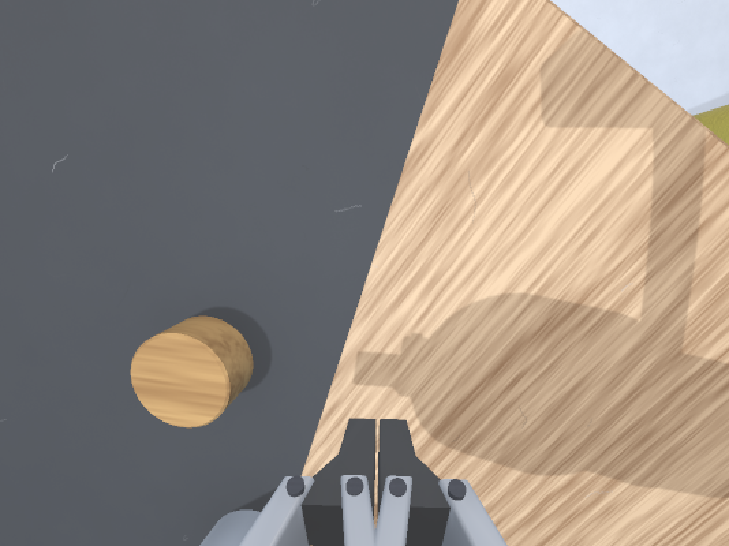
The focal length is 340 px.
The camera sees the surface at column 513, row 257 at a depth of 0.136 m.
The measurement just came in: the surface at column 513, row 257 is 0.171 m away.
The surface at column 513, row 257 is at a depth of 0.171 m.
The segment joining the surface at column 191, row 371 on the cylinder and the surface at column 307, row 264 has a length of 0.079 m.
